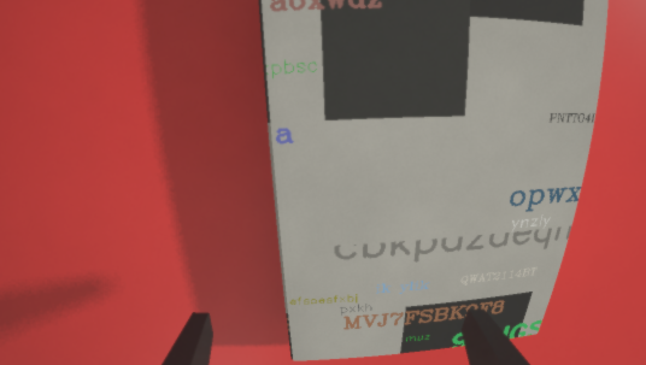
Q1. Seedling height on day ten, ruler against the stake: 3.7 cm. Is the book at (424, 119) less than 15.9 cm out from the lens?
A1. yes

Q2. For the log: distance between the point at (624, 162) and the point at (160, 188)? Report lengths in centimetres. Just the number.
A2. 21

